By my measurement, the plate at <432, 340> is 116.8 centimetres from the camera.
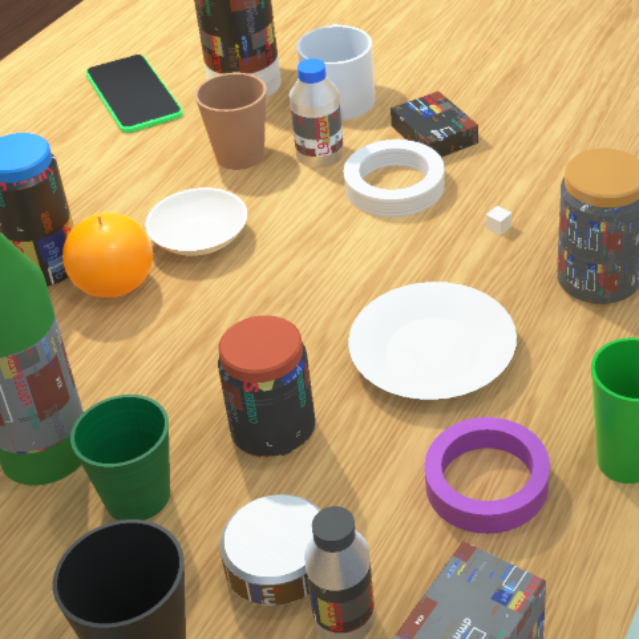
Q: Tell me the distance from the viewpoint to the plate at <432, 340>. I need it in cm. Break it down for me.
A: Depth ≈ 116.8 cm (given)
There's nothing to calculate: the depth is 116.8 cm.
